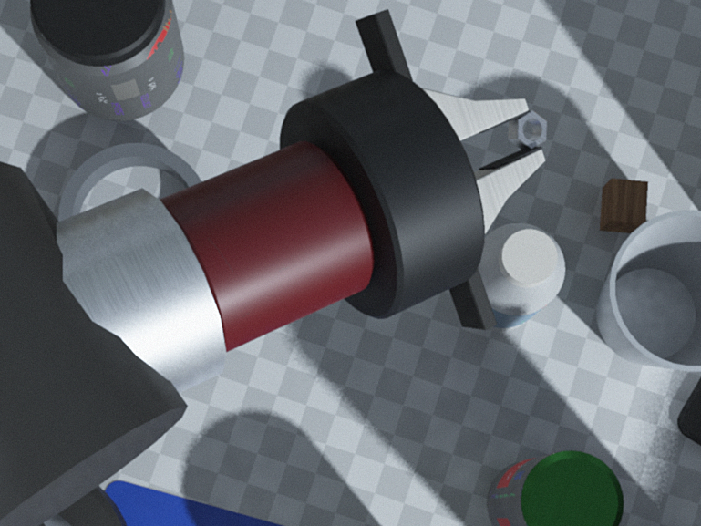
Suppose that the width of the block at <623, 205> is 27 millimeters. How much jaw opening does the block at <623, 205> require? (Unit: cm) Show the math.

True span = 2.7 cm (given)
There's nothing to calculate: the width is 2.7 cm.
